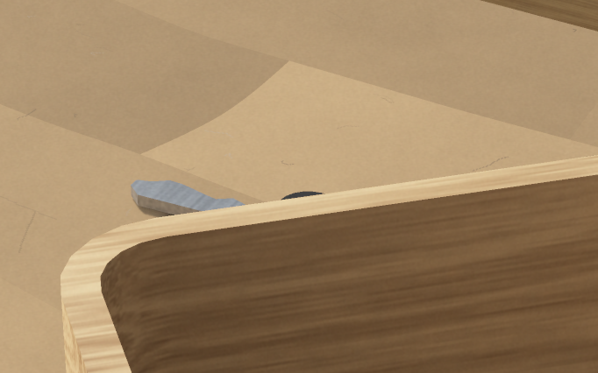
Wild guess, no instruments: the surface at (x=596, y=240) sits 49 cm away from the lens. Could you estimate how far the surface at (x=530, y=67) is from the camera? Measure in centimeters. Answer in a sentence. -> I'd estimate 52.3 cm.
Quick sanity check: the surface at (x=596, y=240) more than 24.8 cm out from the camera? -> Yes.
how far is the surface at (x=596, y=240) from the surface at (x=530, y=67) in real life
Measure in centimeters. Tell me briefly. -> Looks like 14.1 cm.
